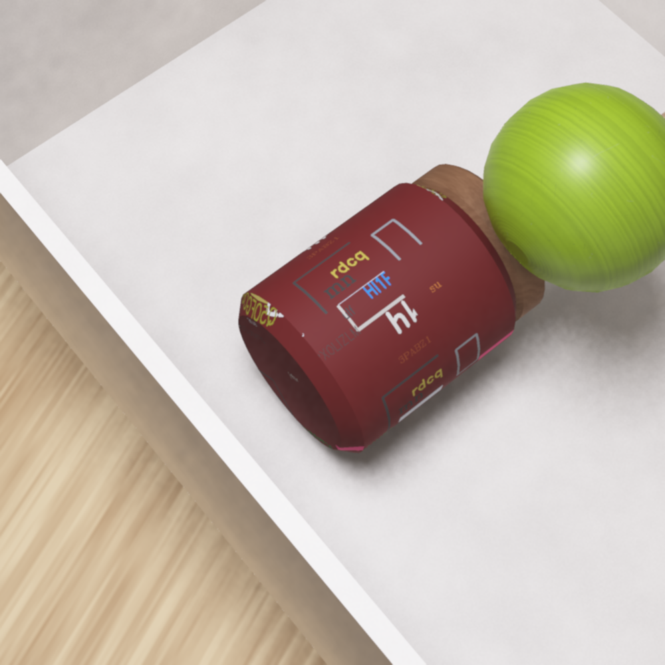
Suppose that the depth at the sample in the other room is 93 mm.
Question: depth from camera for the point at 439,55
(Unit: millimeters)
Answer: Around 590 mm

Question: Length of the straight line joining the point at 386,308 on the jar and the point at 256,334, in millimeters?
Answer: Around 52 mm

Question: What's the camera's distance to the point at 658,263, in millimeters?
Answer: Around 436 mm

